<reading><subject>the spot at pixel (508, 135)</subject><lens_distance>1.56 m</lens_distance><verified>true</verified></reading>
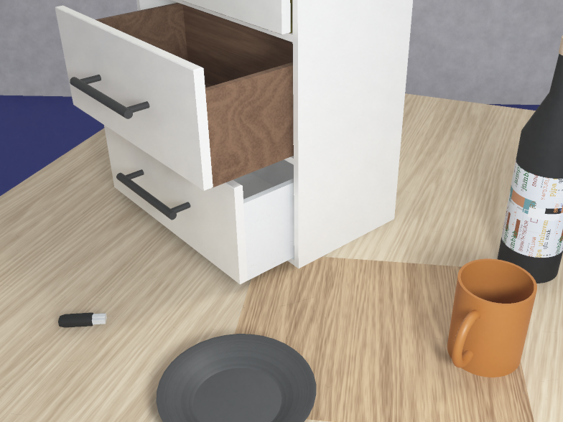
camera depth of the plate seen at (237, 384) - 0.9 m
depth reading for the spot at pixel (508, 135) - 1.56 m
